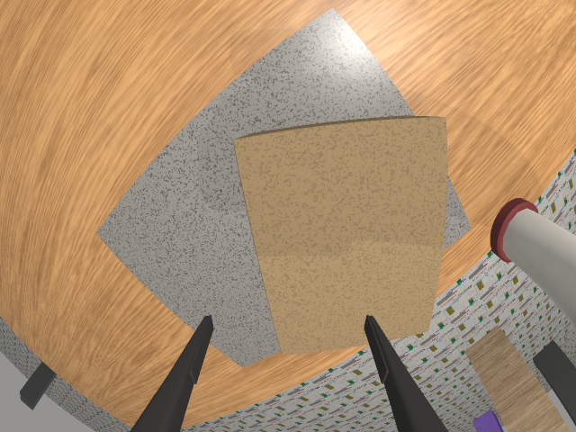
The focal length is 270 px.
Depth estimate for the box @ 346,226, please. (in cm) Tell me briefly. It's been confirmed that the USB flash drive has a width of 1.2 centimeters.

Around 19.6 centimetres.

